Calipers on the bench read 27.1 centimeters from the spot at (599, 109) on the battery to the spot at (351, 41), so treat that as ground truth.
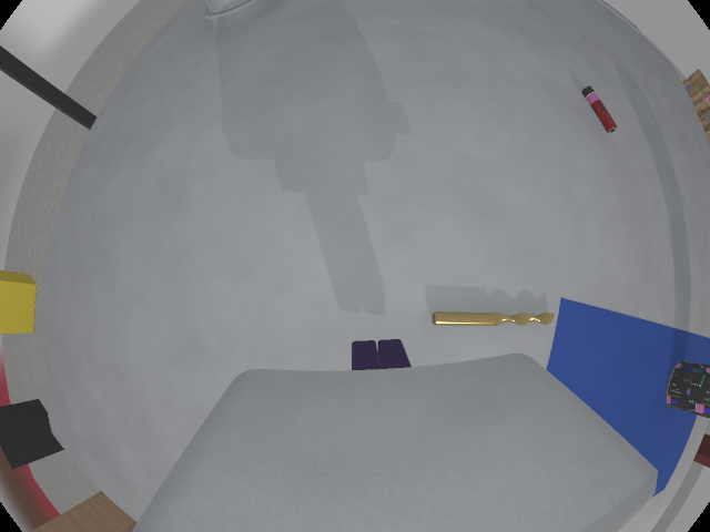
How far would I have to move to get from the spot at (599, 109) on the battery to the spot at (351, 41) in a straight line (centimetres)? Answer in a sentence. You said it's 27.1 centimeters.
